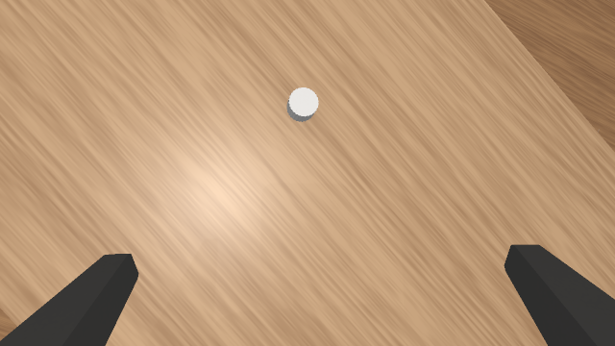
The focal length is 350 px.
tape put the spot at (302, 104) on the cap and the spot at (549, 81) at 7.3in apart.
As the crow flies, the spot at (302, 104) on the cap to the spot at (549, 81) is 7.3in.
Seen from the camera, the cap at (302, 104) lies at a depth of 8.2in.
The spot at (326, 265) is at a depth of 8.4in.
